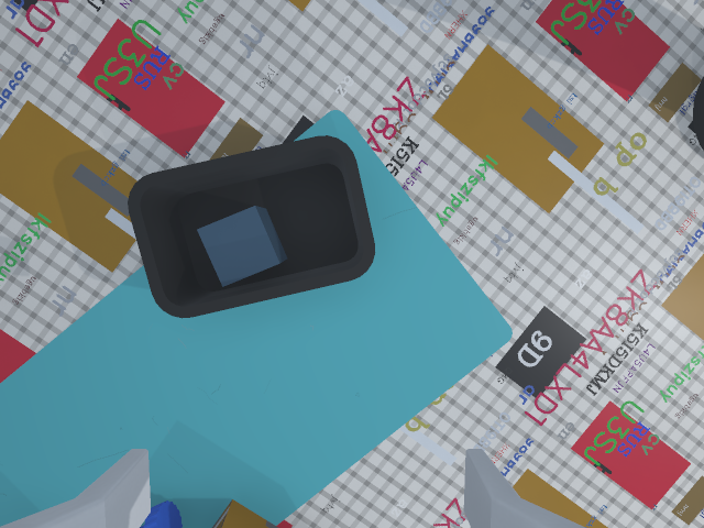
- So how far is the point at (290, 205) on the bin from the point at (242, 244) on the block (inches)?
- 2 in
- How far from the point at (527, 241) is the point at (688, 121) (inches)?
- 5.4 in
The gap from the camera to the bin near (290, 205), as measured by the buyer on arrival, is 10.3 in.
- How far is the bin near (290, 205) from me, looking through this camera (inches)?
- 10.3 in
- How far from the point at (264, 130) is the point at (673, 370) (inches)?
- 13.4 in
